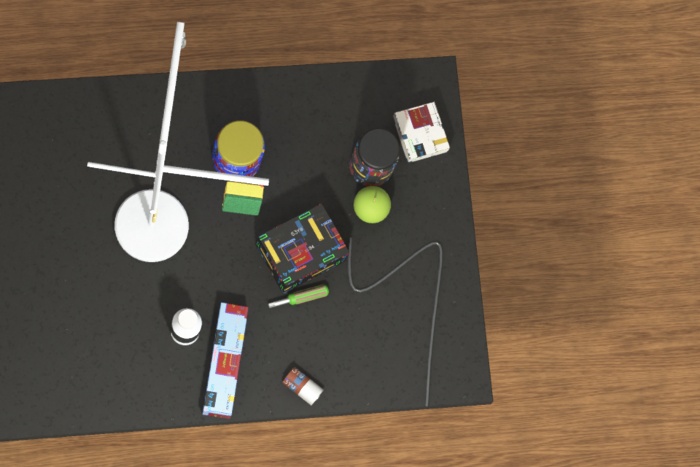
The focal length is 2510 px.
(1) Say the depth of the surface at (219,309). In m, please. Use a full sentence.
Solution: In camera coordinates, the surface at (219,309) has a depth of 4.12 m.
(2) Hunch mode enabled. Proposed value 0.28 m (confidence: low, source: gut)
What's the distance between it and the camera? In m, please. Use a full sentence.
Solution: The surface at (219,309) has a depth from the camera of 4.12 m.
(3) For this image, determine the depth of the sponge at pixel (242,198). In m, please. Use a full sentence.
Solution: The sponge at pixel (242,198) has a depth from the camera of 3.84 m.
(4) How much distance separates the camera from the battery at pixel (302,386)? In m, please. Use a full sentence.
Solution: In camera coordinates, the battery at pixel (302,386) has a depth of 4.1 m.
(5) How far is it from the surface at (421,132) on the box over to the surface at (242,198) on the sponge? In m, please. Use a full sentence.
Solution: Measured point to point, the surface at (421,132) on the box and the surface at (242,198) on the sponge are 0.5 m apart.
